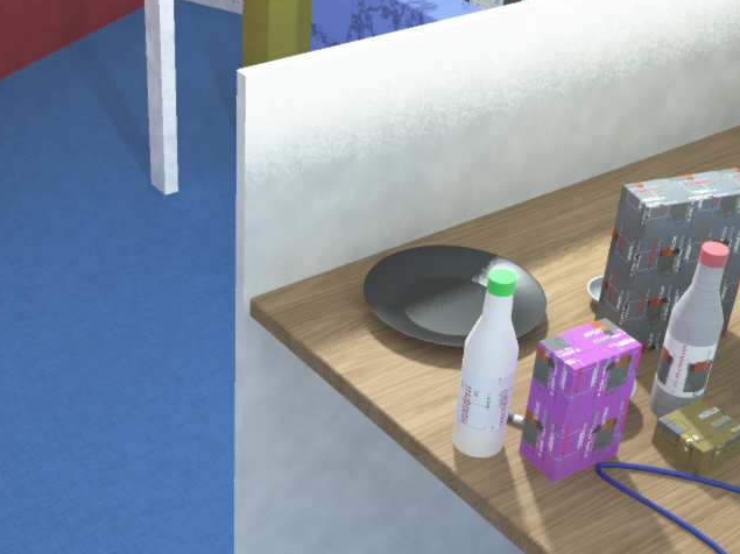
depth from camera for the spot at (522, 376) 1.58 meters
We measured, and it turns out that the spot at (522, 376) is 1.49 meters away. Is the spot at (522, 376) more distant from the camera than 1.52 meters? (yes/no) No
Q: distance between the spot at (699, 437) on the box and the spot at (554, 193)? 0.61 meters
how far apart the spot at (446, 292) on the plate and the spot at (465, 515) 0.68 meters
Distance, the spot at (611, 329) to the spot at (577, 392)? 0.09 meters
